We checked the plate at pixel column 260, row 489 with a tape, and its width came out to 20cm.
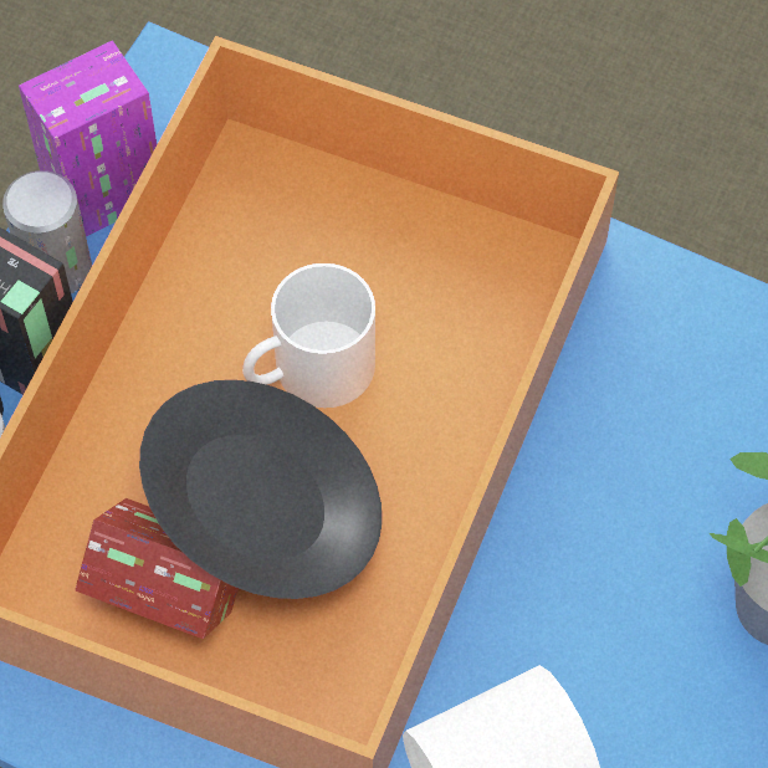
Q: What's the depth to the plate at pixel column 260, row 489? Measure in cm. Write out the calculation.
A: True span ≈ 20.0 cm (from the question)
Edges: (155, 414), (366, 564)
Span in the image = √((366 − 155)² + (564 − 414)²) = 259 px
Focal length ≈ 2180 px
Depth = focal length × true span ÷ span in the image = 2180 × 20.0 ÷ 259 = 168.3 cm
